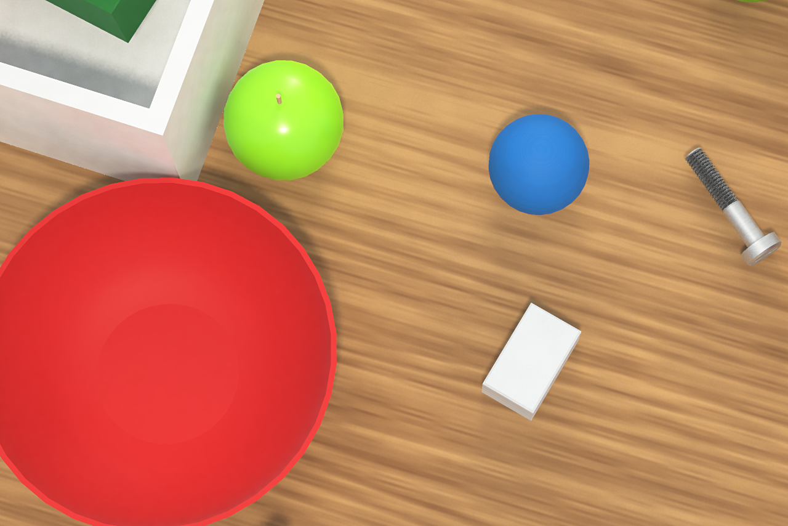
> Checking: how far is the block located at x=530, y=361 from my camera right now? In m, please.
1.119 m
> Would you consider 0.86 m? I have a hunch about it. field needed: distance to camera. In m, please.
1.119 m
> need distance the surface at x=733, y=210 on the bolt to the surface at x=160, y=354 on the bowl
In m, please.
0.333 m
